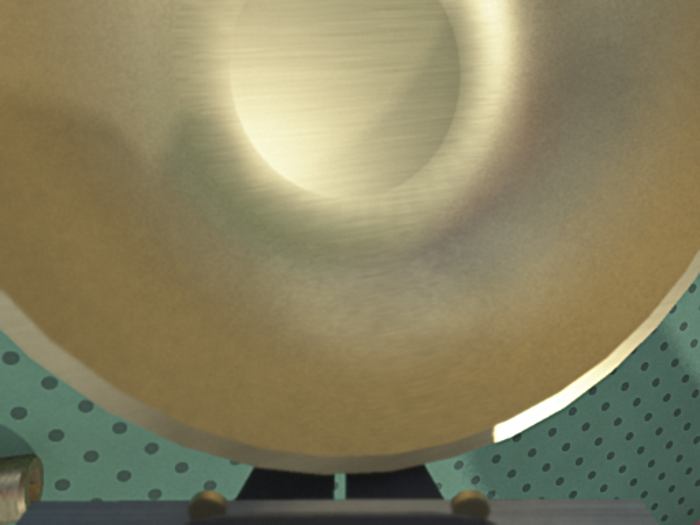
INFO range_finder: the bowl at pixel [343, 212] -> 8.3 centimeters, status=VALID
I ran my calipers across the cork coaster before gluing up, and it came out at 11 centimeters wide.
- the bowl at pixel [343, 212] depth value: 8.3 centimeters
